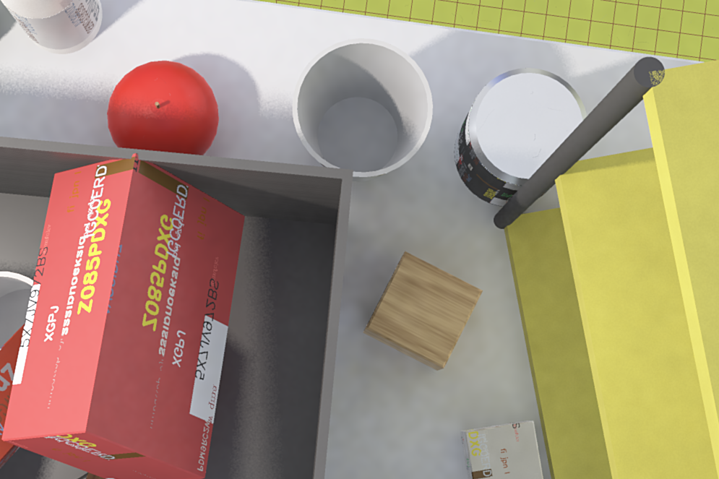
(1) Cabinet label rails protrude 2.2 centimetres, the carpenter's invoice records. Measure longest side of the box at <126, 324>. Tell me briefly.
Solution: I'd put the box at <126, 324> at 17.6 centimetres.
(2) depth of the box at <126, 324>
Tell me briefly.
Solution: 86.4 centimetres from the camera.
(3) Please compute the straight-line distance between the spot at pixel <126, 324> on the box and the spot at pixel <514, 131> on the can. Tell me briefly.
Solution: It's about 28.6 centimetres.
